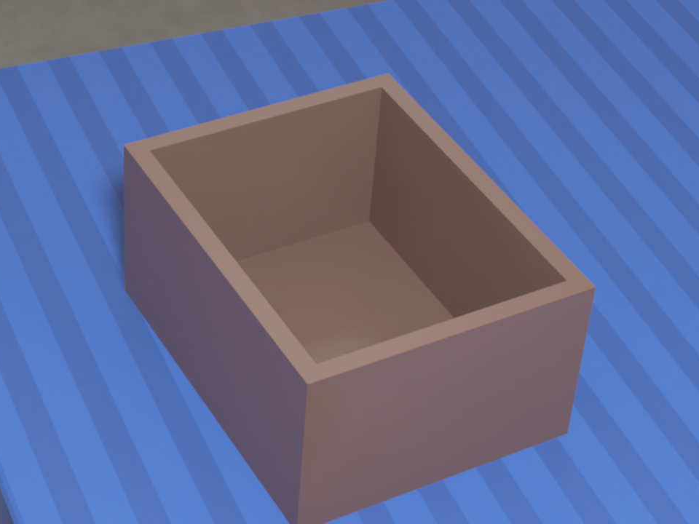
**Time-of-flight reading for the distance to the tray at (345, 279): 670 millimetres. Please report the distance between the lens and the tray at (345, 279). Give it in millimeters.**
670

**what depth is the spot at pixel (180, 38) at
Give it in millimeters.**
781

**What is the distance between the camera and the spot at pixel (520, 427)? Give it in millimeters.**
611

